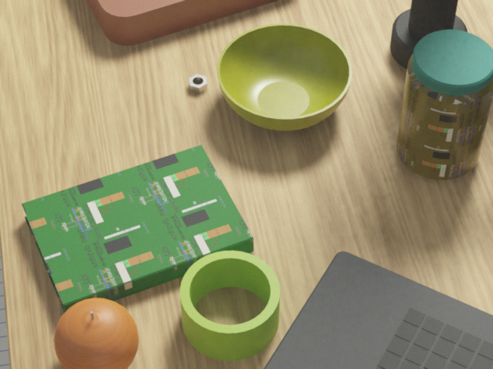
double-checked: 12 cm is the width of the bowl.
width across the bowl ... 12 cm.
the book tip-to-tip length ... 16.5 cm.
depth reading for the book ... 100.1 cm.
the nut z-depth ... 113 cm.
